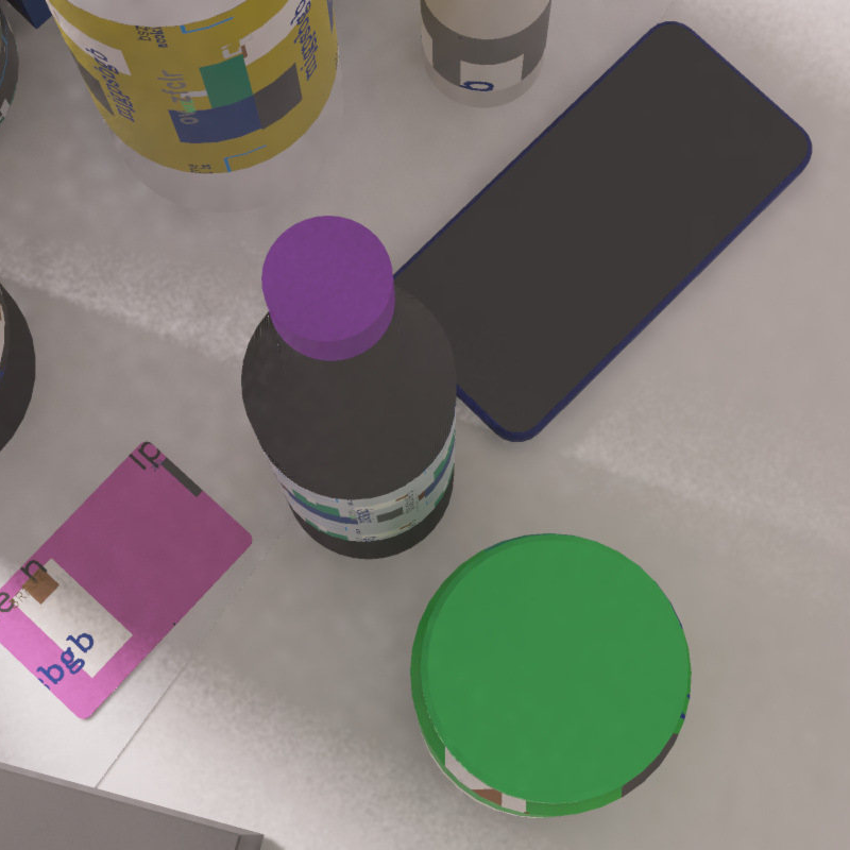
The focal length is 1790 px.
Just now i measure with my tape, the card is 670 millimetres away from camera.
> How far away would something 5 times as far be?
3350 millimetres
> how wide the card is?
58 millimetres
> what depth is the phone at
691 millimetres
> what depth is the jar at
543 millimetres
